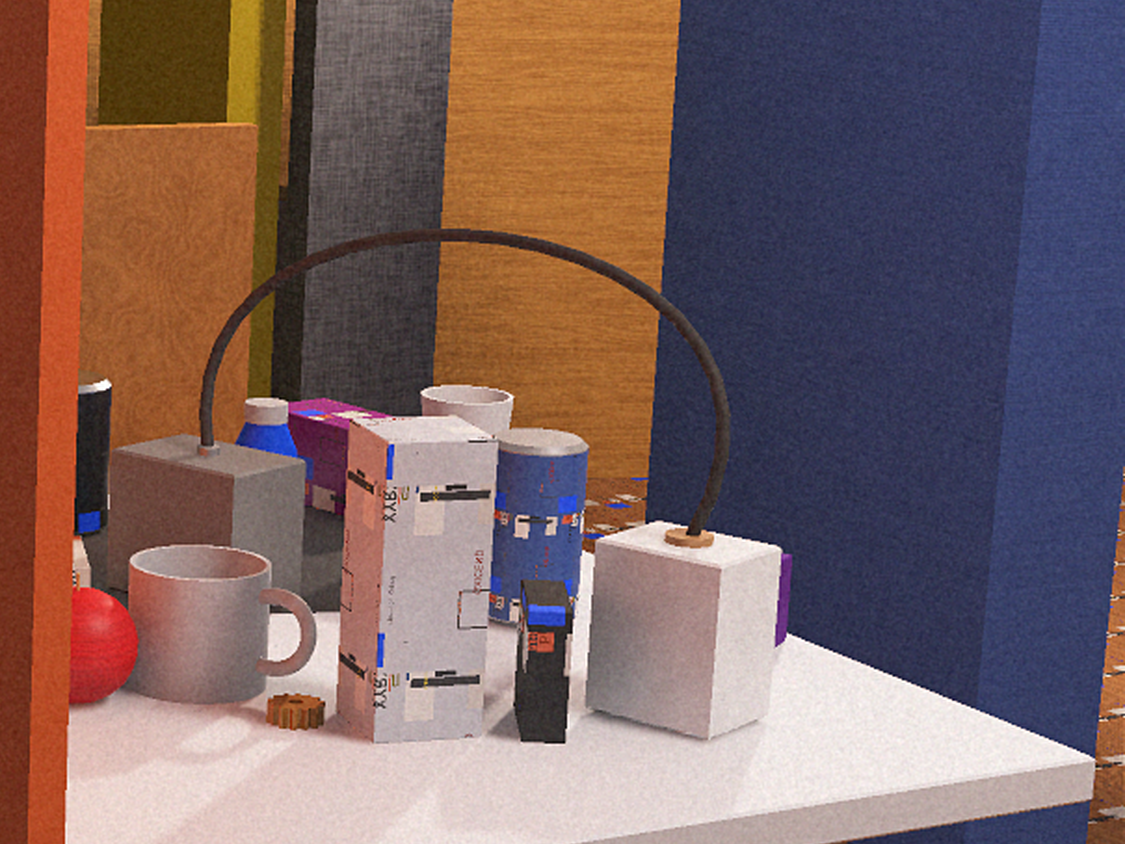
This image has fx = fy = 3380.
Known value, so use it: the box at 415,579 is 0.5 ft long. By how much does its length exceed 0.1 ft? 0.4 ft
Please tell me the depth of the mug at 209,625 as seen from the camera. ~5.3 ft
